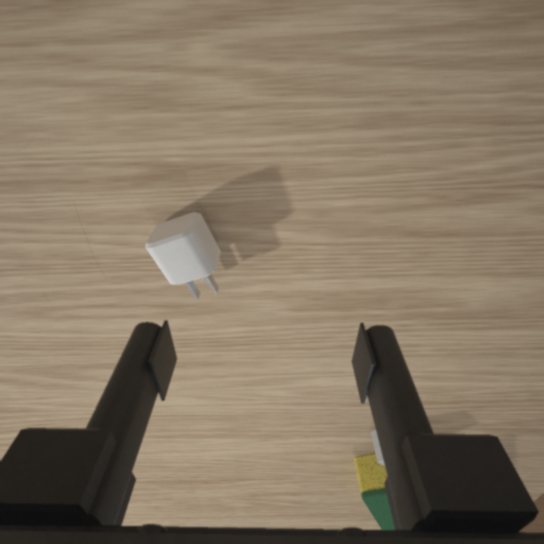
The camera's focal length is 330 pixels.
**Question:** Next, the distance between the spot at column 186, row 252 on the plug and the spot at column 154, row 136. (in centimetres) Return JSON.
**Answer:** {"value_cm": 6}

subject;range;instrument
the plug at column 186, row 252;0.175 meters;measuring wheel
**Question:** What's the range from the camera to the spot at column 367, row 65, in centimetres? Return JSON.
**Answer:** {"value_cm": 14.9}

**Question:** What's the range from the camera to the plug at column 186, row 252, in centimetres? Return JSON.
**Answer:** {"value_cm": 17.5}

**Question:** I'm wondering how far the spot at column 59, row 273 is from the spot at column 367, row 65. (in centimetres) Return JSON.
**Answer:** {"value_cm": 21.8}

